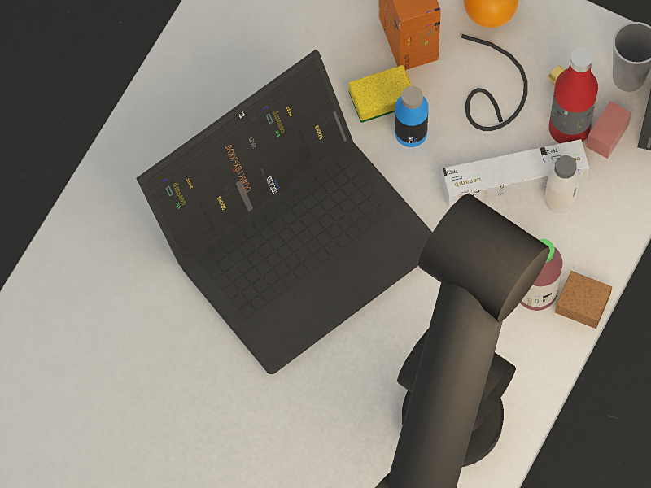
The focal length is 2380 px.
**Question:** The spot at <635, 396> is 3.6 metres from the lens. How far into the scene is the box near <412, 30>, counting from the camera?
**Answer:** 2.97 metres

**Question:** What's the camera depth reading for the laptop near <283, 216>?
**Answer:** 2.99 metres

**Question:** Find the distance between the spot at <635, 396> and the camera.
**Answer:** 3.6 metres

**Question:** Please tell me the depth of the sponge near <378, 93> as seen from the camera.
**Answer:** 3.03 metres

